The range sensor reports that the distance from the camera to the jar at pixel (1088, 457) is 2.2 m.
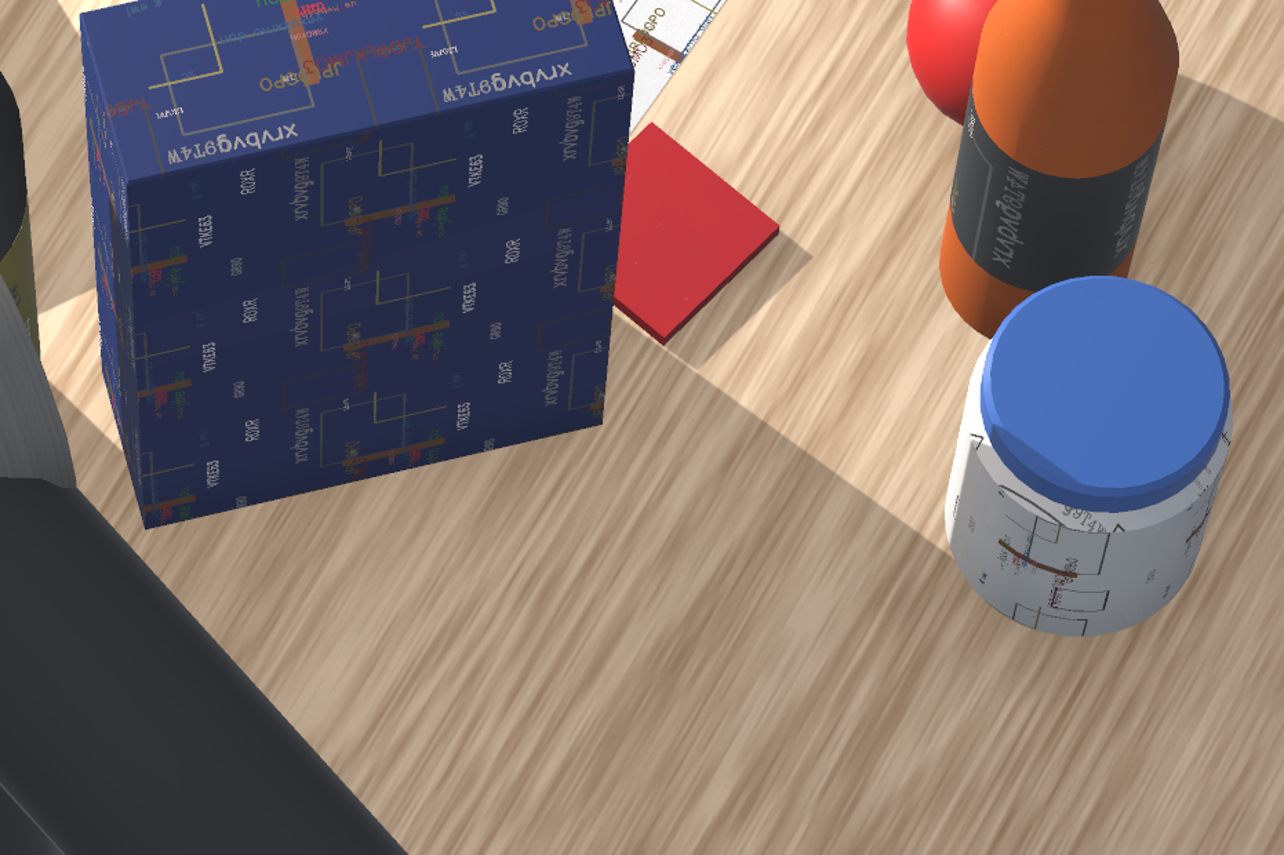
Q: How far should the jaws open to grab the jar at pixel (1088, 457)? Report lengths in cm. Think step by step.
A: Distance from the camera ≈ 220.0 cm, as given
Edge pixels: (959, 429), (1217, 482)
Span in pixels = √((1217 - 959)² + (482 - 429)²) = 263 px
Focal length ≈ 6560 px
Physical span = distance from the camera · span in pixels / focal length = 220.0 · 263 / 6560 = 8.8 cm
